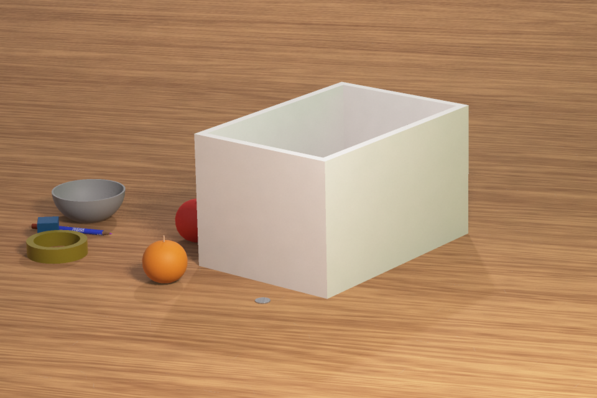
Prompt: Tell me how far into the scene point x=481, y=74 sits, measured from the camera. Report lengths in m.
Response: approx. 4.75 m

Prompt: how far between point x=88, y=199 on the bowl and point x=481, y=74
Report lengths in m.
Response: approx. 1.13 m

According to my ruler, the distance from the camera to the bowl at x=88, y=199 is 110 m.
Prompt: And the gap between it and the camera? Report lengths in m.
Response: It looks closer to 3.93 m, so I'd double-check that 110 m.

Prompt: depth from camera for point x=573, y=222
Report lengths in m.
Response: approx. 3.82 m

